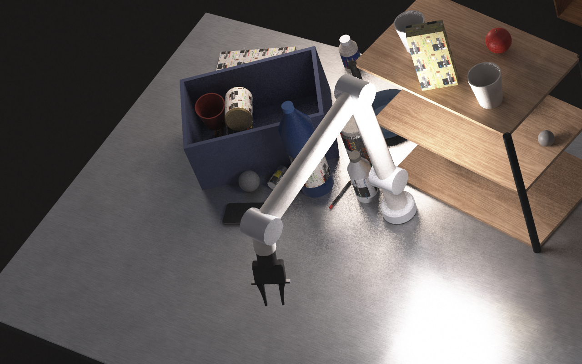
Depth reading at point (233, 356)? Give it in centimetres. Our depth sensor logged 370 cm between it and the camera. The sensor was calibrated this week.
370 centimetres.
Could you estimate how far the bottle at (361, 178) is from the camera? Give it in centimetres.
381 centimetres.
